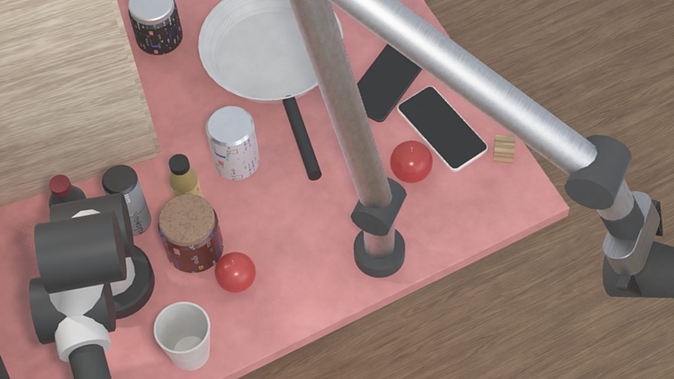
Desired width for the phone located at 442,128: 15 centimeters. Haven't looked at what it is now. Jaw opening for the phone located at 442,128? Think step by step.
Distance ≈ 208.0 cm
Endpoints: (425, 143), (458, 114)
Span in pixels = √((458 − 425)² + (143 − 114)²) = 44 px
Focal length ≈ 1280 px
Real span = distance × span in pixels ÷ focal length = 208.0 × 44 ÷ 1280 = 7.2 cm
